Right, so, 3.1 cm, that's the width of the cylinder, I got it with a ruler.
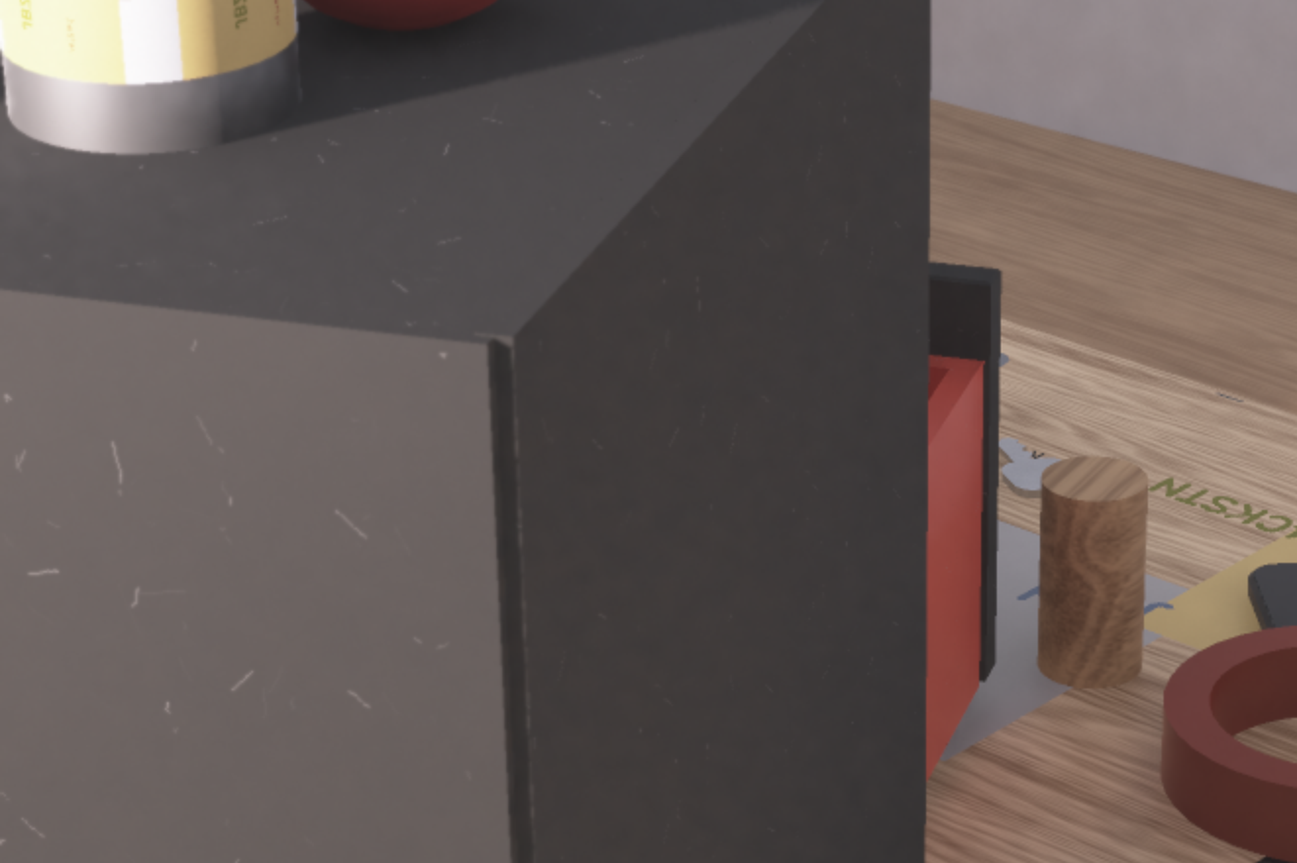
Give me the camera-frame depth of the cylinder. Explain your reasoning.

True span ≈ 3.1 cm (as stated)
Edges: (1041, 571), (1145, 573)
Apparent span = √((1145 - 1041)² + (573 - 571)²) = 104 px
Focal length ≈ 4010 px
Distance from the camera = focal length · true span / apparent span = 4010 · 3.1 / 104 = 119.5 cm
